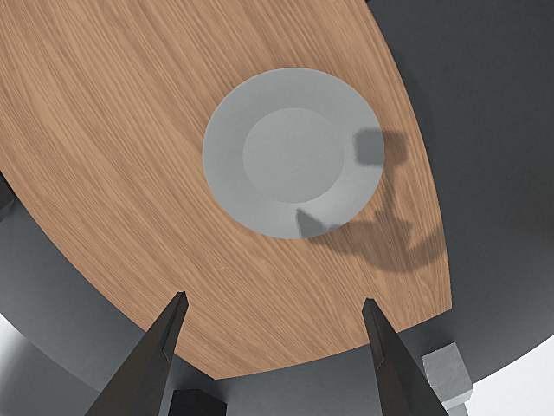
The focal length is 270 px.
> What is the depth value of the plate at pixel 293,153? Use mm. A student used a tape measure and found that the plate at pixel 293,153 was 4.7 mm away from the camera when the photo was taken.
4.7 mm can't be right. It looks like about 320 mm.
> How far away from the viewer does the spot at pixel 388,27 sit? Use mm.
775 mm or so.
